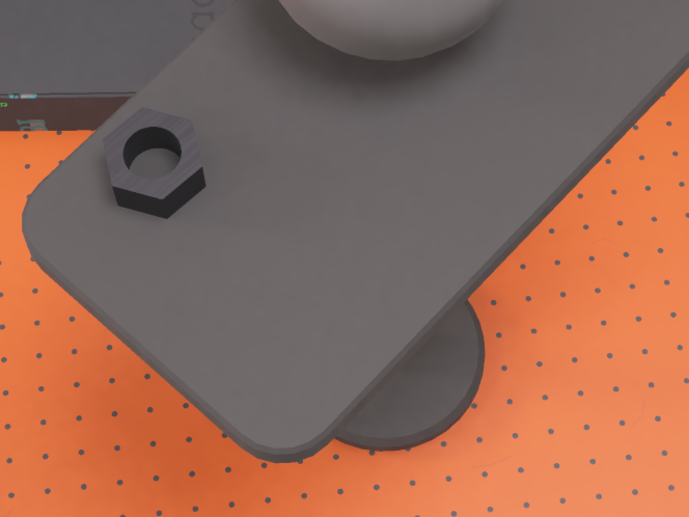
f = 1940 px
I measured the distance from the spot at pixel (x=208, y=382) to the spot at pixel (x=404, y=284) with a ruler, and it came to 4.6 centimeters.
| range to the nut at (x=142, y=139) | 41.6 centimeters |
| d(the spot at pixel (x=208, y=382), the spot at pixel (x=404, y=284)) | 4.6 centimeters |
